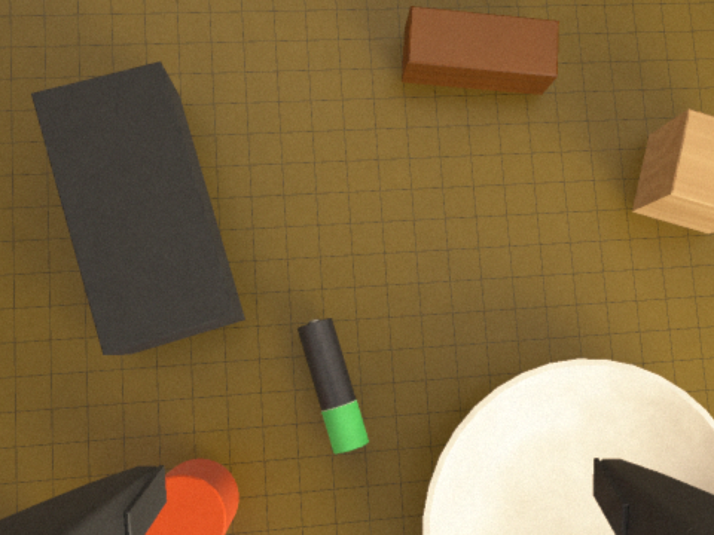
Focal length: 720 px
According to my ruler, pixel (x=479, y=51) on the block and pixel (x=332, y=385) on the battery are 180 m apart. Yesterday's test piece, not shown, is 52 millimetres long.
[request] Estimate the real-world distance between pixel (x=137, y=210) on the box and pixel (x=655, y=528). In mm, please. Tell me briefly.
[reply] roughly 283 millimetres
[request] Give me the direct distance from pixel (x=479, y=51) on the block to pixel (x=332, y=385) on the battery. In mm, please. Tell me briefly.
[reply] It looks closer to 185 millimetres, so I'd double-check that 180 m.
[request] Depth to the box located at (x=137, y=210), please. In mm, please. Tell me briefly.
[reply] I'd estimate 328 millimetres.
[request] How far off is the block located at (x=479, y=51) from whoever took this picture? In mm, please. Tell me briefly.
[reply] Around 364 millimetres.
